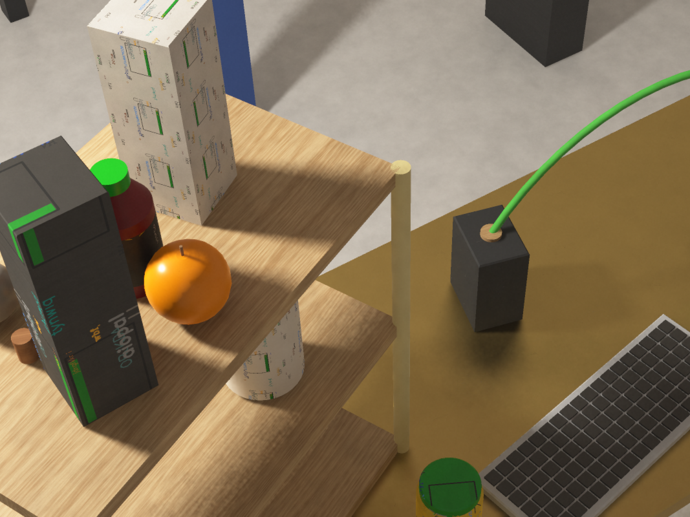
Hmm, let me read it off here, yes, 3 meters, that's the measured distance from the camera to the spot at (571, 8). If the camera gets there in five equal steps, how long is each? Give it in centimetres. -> It works out to 60 centimetres.
